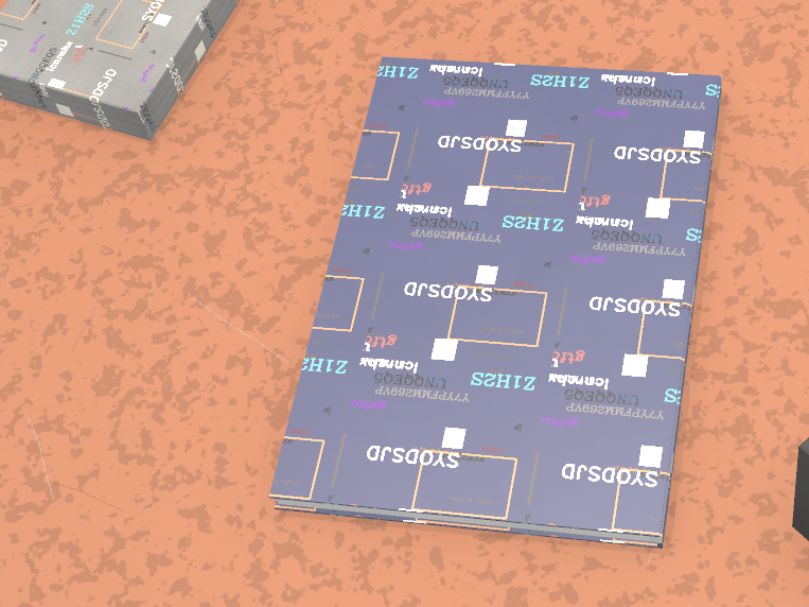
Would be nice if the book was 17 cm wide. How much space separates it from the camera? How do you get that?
Real size ≈ 15.7 cm
Edges: (327, 270), (692, 317)
Size in pixels = √((692 − 327)² + (317 − 270)²) = 368 px
Focal length ≈ 1730 px
Distance = focal length × real size ÷ size in pixels = 1730 × 15.7 ÷ 368 = 73.8 cm
